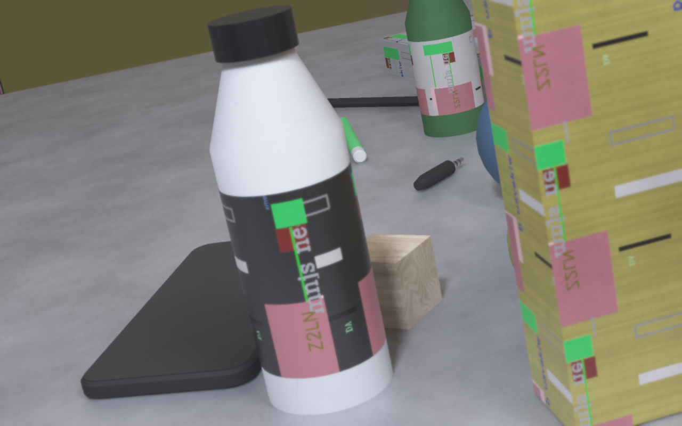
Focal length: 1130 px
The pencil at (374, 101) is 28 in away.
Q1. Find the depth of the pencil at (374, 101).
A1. 28 in.

